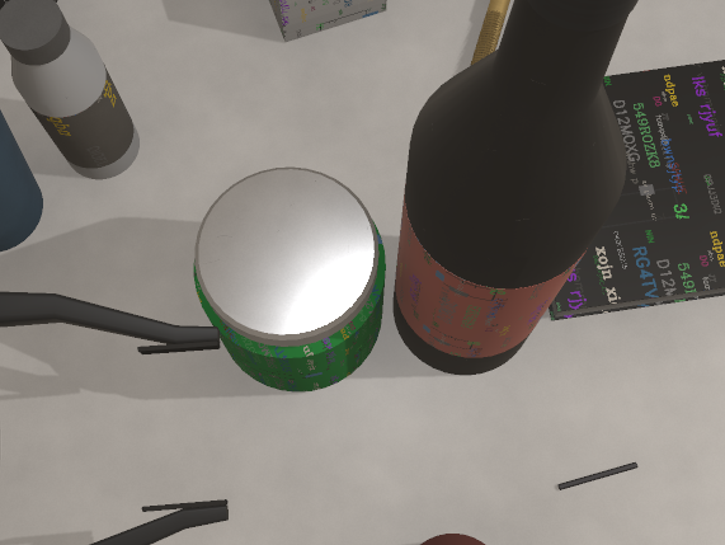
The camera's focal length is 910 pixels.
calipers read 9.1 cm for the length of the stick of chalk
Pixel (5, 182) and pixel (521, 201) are 27.8 cm apart.
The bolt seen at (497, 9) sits 54 cm from the camera.
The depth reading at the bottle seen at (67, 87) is 43.5 cm.
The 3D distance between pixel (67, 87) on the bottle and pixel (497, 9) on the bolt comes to 25.3 cm.
